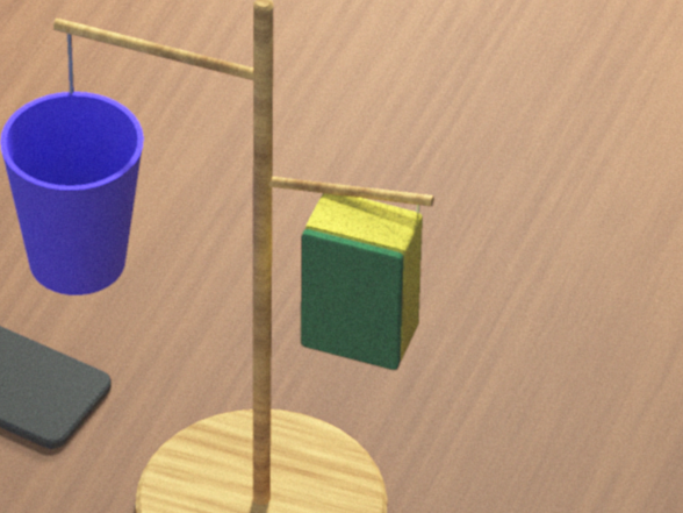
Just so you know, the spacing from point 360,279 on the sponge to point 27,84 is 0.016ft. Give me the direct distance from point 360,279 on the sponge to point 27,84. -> About 1.8ft, going by the photo. Is 0.016ft a typo?
